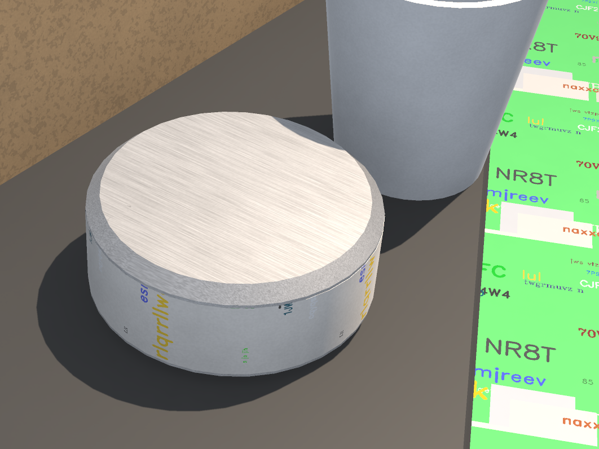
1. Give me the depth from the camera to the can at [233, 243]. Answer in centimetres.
36.4 cm.
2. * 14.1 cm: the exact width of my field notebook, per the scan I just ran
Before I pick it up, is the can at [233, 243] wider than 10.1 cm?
No.
